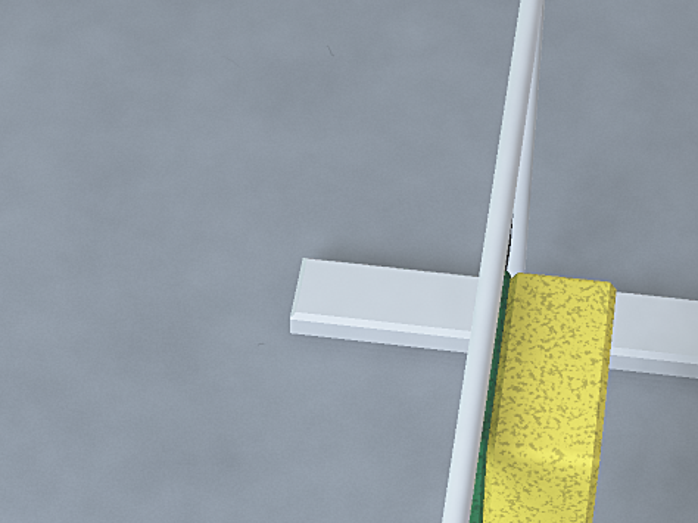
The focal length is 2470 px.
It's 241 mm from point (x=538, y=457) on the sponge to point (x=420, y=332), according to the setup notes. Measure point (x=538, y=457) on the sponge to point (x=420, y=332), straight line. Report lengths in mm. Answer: 241 mm
